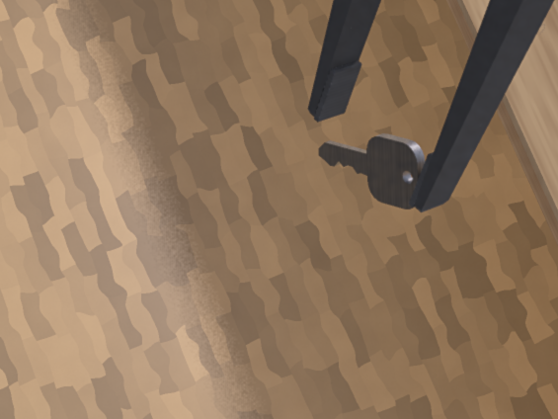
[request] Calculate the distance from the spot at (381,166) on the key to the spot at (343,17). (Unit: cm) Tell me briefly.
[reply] Approximately 4.8 cm.
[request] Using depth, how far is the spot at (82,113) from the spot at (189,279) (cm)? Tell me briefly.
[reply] ~15.3 cm
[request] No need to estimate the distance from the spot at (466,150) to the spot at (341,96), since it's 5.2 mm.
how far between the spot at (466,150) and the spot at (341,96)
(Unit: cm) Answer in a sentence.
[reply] It looks closer to 5.2 cm, so I'd double-check that 5.2 mm.
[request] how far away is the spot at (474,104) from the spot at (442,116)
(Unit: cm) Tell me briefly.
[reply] Roughly 109.8 cm.
